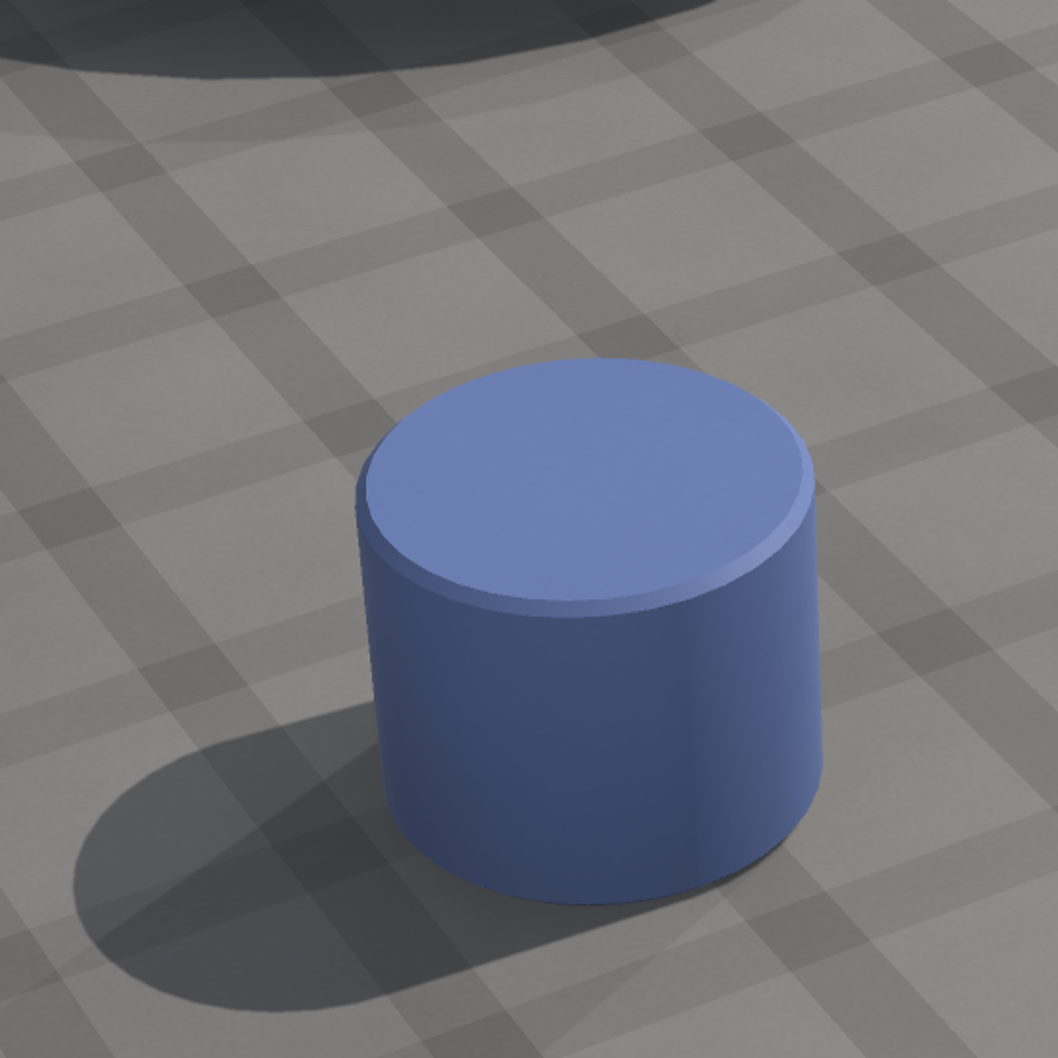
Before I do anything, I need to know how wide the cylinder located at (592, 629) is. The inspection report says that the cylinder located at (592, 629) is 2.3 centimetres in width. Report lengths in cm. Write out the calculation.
True span ≈ 2.3 cm (your figure)
There's nothing to calculate: the width is 2.3 cm.
